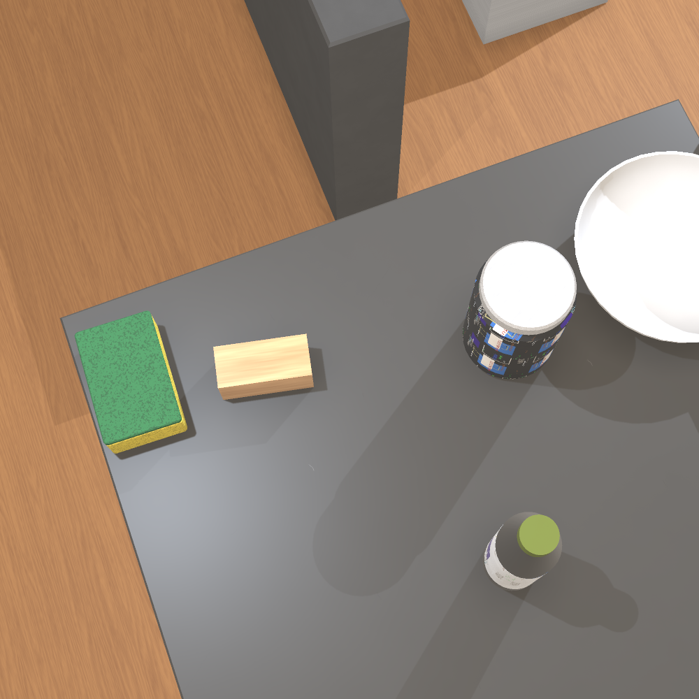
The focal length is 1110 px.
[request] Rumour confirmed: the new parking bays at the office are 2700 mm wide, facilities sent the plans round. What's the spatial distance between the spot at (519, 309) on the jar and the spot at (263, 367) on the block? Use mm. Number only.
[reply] 238
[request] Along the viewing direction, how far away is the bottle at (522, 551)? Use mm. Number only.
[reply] 842
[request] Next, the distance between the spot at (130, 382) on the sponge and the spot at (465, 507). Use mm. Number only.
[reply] 320
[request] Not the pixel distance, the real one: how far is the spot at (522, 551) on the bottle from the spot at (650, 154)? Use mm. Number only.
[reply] 424
